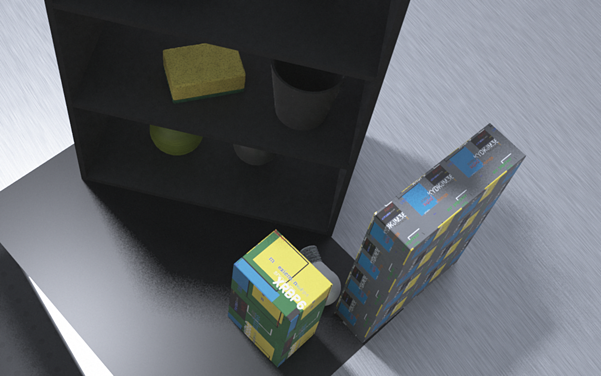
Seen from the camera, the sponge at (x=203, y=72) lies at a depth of 40.4 in.
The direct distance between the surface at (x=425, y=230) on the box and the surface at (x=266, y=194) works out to 14.3 in.
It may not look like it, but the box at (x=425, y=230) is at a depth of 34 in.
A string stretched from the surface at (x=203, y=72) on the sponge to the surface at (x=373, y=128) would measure 13.4 in.
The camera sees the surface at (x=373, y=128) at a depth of 49.5 in.
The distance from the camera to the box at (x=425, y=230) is 34 in.
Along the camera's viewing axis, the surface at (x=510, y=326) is 44.3 in out.
